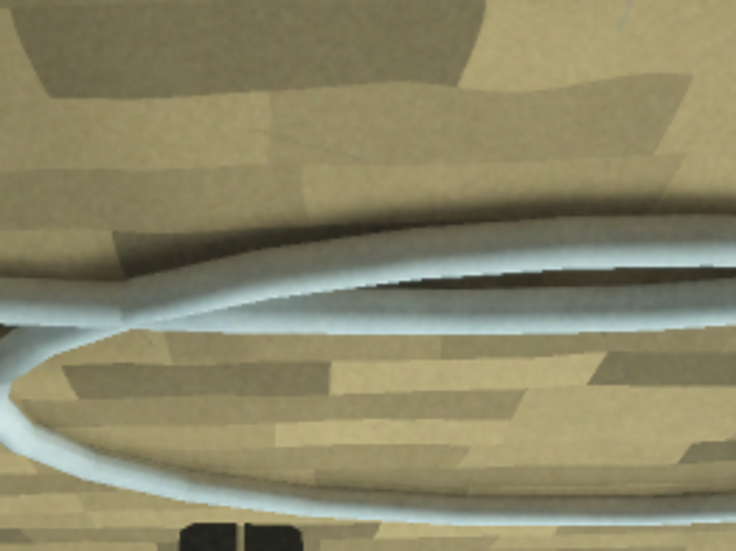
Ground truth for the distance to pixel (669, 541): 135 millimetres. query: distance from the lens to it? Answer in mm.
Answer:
135
